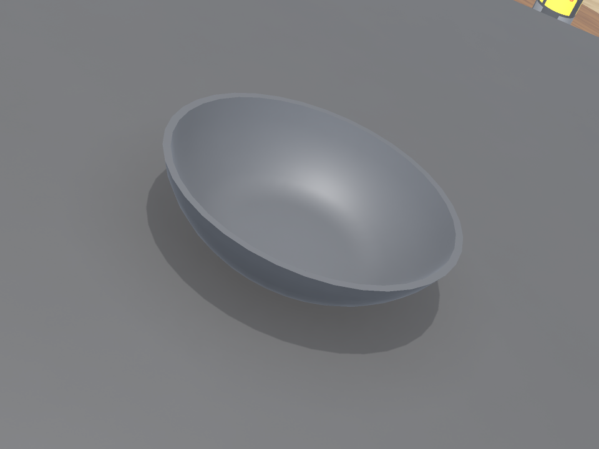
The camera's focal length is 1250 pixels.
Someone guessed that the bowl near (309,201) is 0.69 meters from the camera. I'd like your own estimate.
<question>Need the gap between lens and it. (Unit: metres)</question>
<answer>0.501</answer>
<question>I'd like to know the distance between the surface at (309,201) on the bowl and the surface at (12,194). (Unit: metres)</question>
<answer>0.121</answer>
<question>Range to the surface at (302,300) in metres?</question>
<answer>0.434</answer>
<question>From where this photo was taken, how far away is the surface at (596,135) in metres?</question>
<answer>0.667</answer>
